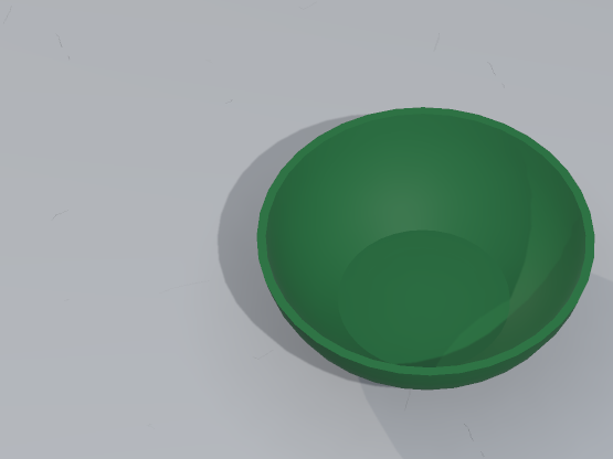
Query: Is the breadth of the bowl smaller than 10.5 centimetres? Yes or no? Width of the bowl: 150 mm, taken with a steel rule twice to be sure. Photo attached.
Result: No
